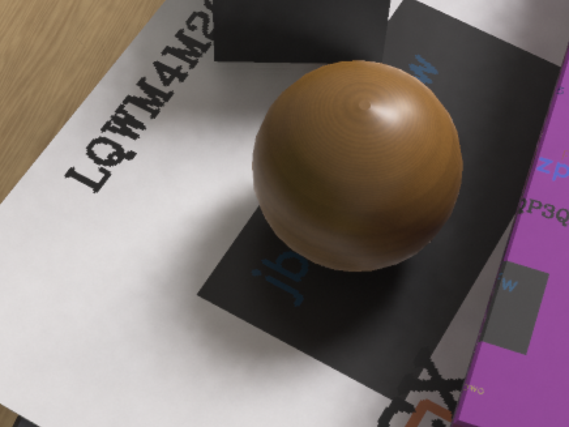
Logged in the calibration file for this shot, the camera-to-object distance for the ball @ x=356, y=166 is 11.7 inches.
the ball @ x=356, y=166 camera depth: 11.7 inches
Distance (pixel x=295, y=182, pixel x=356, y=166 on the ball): 0.6 inches
